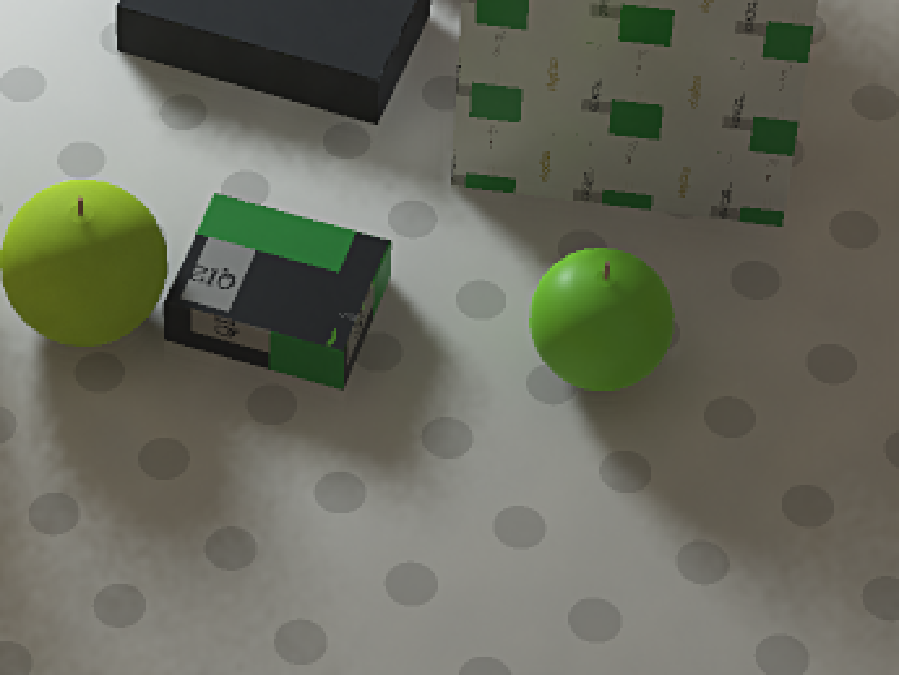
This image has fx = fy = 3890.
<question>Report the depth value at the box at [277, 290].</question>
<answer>About 5.7 ft from the camera.</answer>
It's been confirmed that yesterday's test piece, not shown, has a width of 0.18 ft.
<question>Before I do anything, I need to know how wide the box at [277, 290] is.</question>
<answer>I'd estimate 0.3 ft.</answer>
